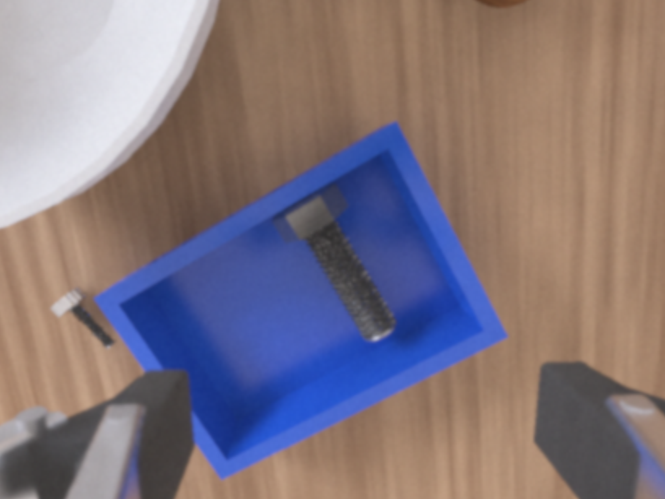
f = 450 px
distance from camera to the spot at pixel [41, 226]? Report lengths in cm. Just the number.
18.5
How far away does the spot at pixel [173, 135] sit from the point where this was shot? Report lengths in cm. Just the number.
18
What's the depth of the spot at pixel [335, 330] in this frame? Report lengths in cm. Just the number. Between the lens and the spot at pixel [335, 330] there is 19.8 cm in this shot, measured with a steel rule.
19.8
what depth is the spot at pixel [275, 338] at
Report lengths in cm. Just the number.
19.8
